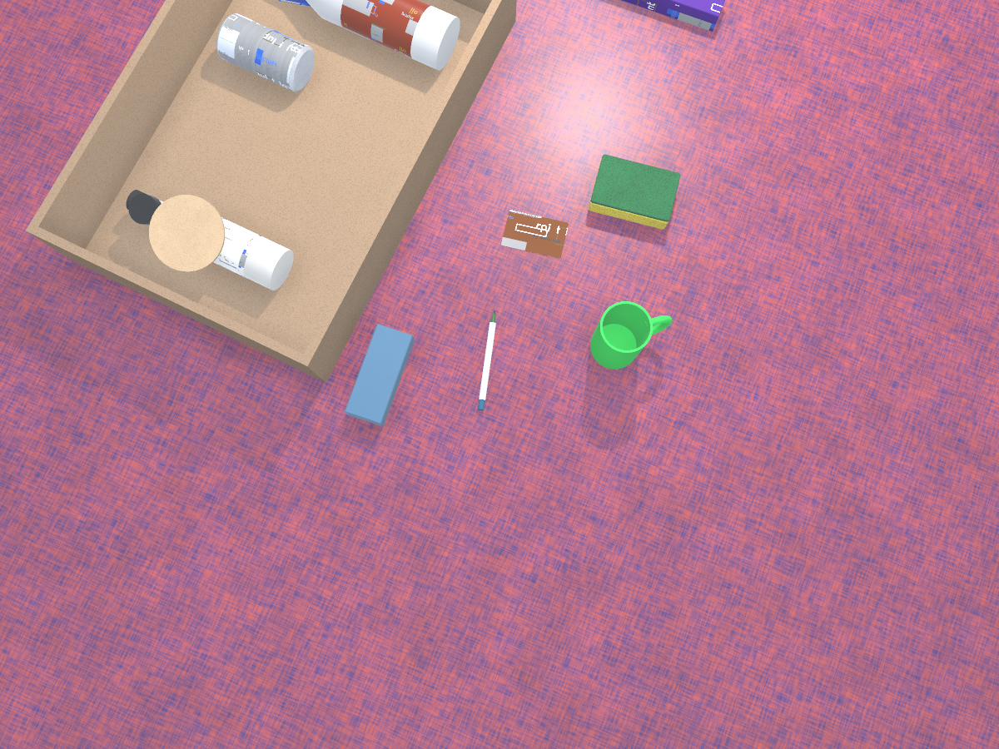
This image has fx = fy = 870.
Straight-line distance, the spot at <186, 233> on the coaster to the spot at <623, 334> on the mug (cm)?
approx. 60 cm
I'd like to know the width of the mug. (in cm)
approx. 9.6 cm
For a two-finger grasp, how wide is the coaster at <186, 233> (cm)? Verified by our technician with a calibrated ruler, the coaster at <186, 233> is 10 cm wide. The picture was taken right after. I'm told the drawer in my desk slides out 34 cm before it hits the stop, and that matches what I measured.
10 cm
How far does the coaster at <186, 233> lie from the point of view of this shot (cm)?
approx. 114.5 cm
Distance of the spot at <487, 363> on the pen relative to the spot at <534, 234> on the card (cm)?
approx. 19.8 cm
